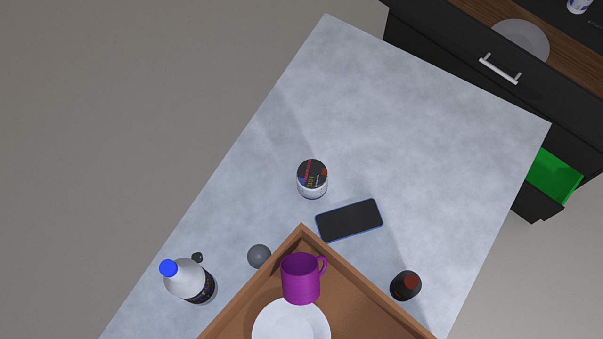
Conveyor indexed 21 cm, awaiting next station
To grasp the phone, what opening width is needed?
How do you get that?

Distance from the camera ≈ 124.9 cm
Edges: (344, 206), (353, 235)
Size in pixels = √((353 - 344)² + (235 - 206)²) = 30 px
Focal length ≈ 530 px
Physical size = distance from the camera × size in pixels / focal length = 124.9 × 30 / 530 = 7.1 cm
